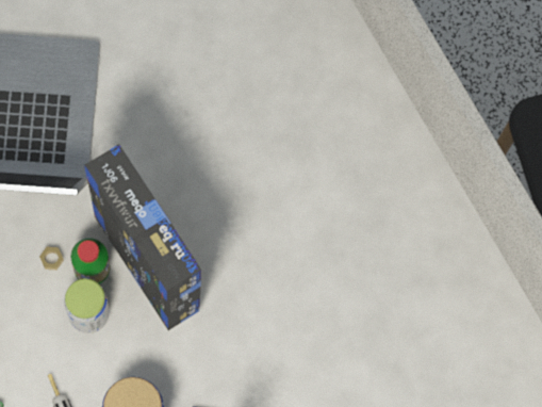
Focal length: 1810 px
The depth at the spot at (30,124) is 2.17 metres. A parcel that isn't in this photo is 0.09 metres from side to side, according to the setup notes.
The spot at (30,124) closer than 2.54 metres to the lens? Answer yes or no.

Yes

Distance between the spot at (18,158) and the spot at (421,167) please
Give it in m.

I get 0.48 metres.

